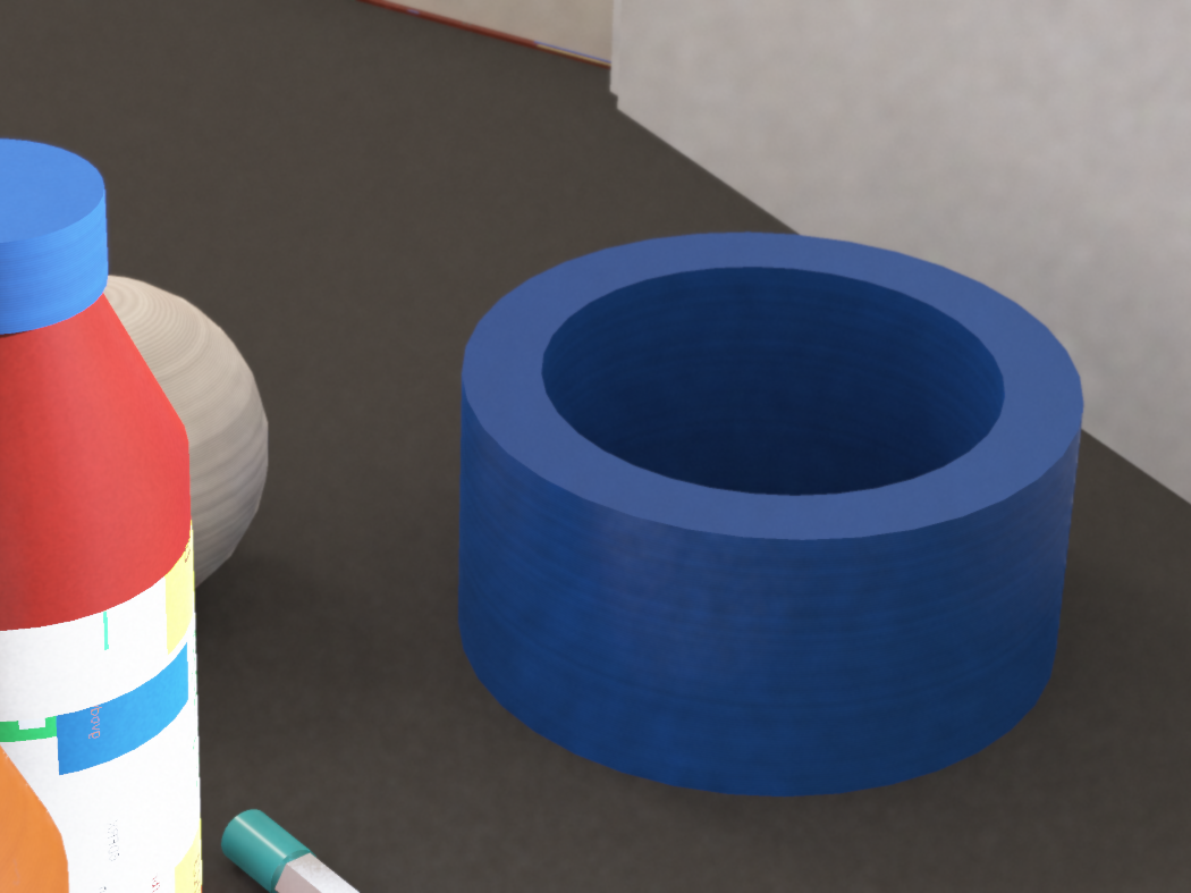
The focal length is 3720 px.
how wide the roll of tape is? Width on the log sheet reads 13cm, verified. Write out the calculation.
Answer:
Actual size ≈ 13.0 cm, as given
There's nothing to calculate: the width is 13.0 cm.
